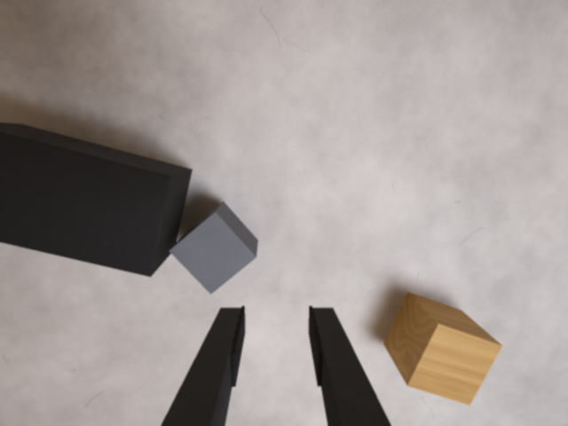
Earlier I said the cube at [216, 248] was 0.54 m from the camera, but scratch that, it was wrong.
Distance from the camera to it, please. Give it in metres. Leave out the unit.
0.211
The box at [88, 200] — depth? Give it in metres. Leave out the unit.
0.186
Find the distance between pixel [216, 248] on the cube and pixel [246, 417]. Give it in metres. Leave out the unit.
0.166
